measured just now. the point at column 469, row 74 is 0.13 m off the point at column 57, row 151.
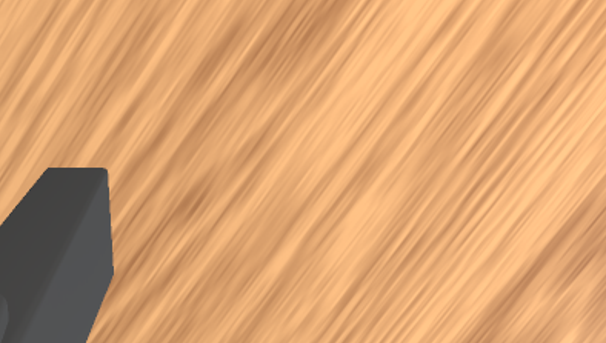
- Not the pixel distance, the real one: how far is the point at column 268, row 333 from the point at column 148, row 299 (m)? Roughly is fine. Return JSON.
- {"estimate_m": 0.04}
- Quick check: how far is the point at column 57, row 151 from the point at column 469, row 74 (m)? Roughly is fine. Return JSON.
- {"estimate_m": 0.13}
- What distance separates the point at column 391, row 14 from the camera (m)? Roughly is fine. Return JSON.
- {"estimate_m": 0.33}
